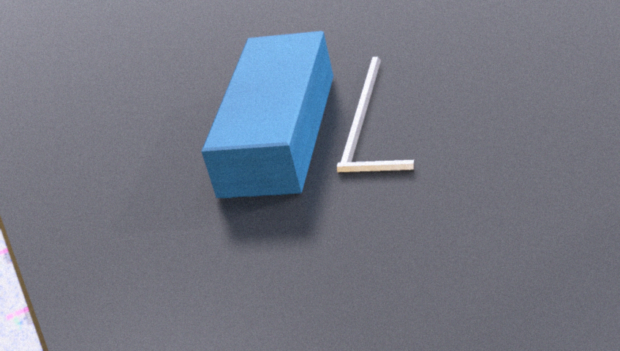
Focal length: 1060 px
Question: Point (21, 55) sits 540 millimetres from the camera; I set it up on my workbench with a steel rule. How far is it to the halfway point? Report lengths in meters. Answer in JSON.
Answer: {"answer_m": 0.27}

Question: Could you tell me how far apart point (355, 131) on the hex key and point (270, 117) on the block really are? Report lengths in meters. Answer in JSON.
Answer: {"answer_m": 0.037}

